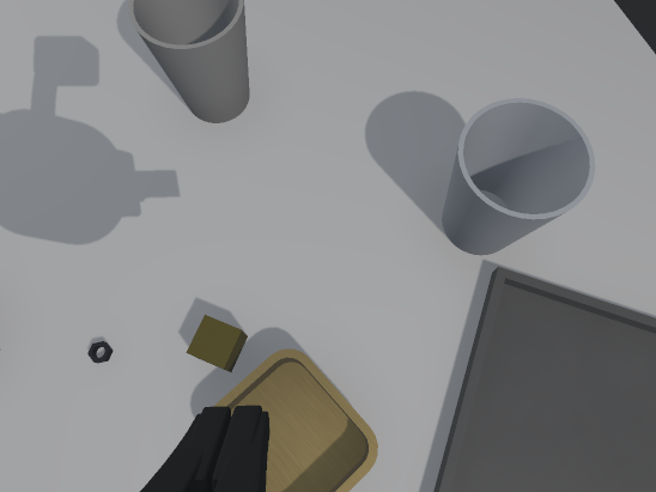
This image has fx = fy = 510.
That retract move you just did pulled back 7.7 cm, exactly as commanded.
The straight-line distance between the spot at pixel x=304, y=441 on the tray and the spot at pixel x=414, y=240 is 16 cm.
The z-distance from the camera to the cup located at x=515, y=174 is 35.6 cm.
